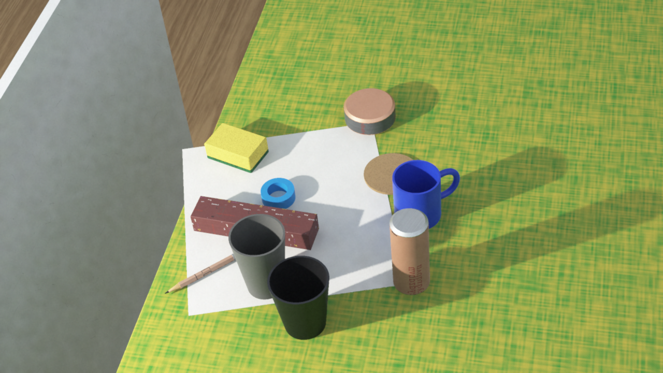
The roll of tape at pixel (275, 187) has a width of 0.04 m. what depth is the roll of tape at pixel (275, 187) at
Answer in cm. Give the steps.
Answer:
True size = 4.0 cm (from the question)
Edge pixels: (260, 193), (294, 193)
Size in pixels = 294 − 260 = 34 px
Focal length ≈ 1110 px
Distance = focal length × true size ÷ size in pixels = 1110 × 4.0 ÷ 34 = 130.6 cm
